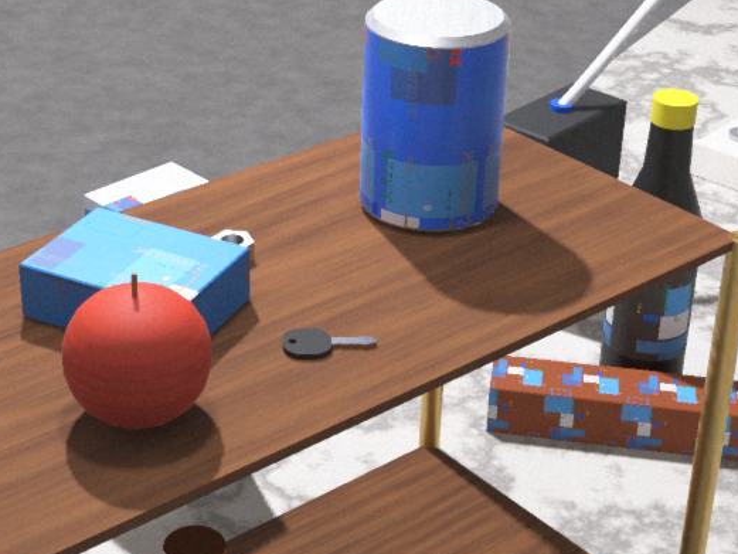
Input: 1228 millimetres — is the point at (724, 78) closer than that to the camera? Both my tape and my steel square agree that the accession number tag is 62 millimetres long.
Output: no
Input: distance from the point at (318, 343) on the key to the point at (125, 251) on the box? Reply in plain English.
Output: The direct distance between the point at (318, 343) on the key and the point at (125, 251) on the box works out to 102 millimetres.
